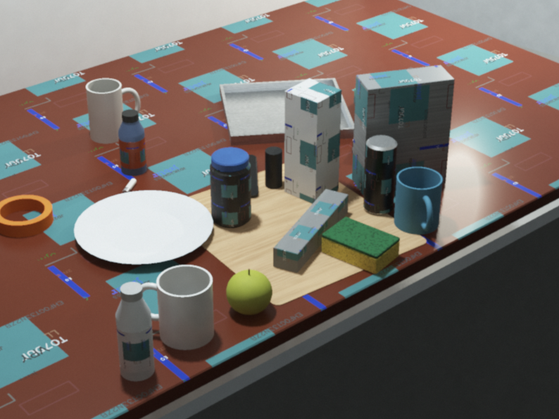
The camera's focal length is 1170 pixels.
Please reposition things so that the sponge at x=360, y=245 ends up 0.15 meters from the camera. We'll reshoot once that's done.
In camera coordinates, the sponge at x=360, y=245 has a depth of 1.88 meters.
